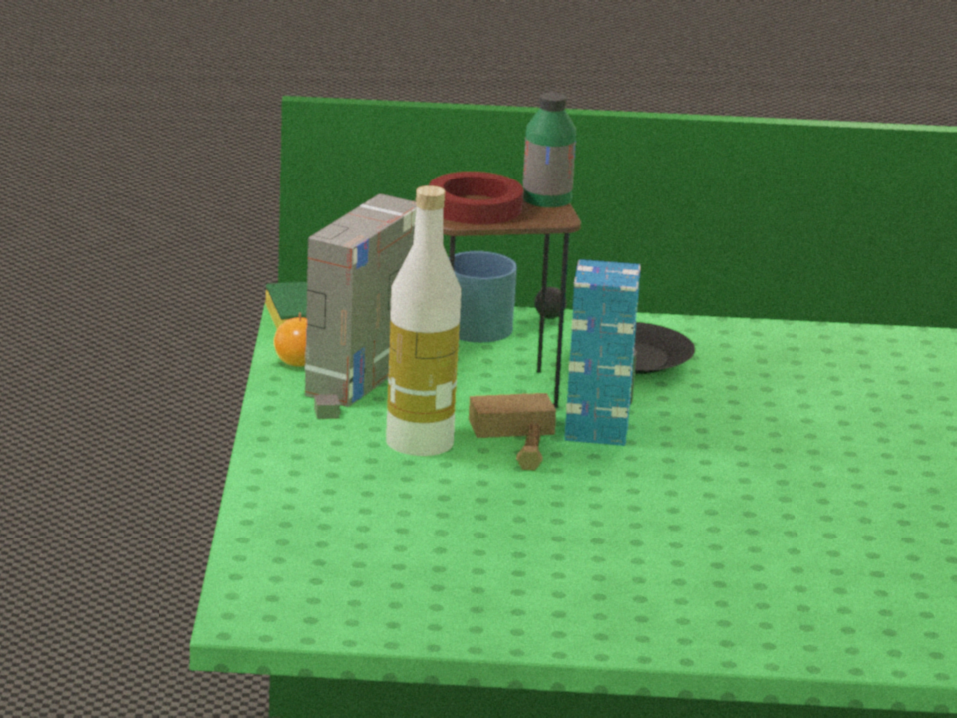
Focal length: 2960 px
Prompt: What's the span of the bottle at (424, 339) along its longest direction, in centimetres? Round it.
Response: 31 cm

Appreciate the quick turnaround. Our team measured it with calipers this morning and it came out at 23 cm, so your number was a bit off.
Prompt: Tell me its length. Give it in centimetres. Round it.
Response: 23 cm

